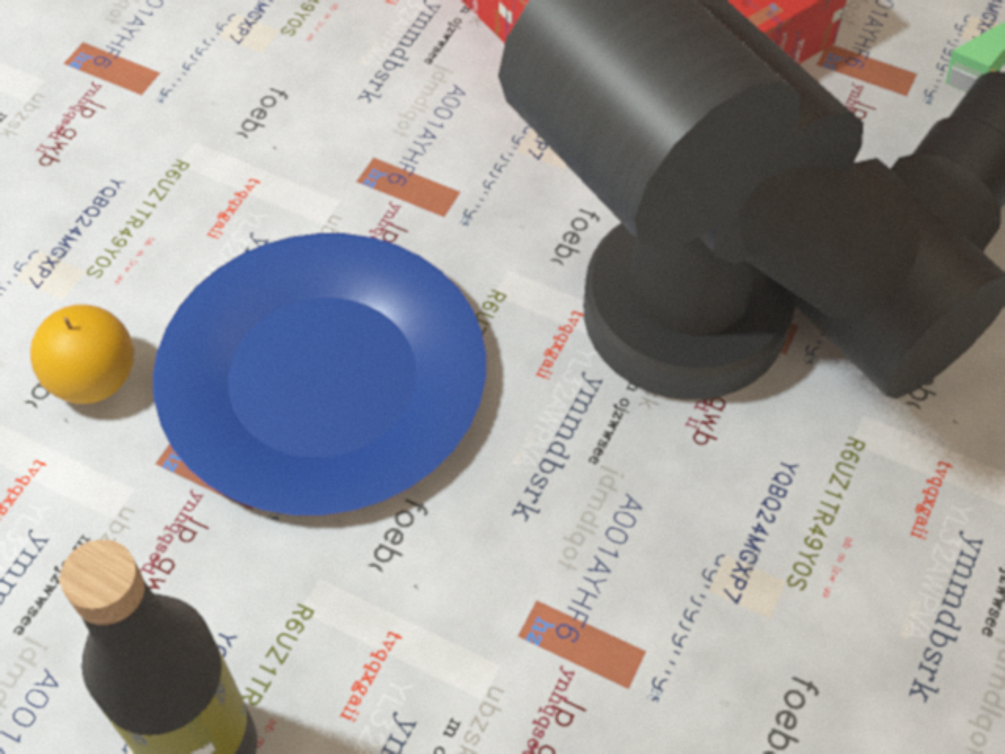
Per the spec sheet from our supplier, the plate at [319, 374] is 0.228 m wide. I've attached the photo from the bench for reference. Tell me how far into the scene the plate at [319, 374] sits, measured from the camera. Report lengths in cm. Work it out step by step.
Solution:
True size = 22.8 cm (as stated)
Edges: (153, 373), (484, 373)
Apparent size = 484 - 153 = 331 px
Focal length ~ 1410 px
Depth = focal length * true size / apparent size = 1410 * 22.8 / 331 = 97.1 cm
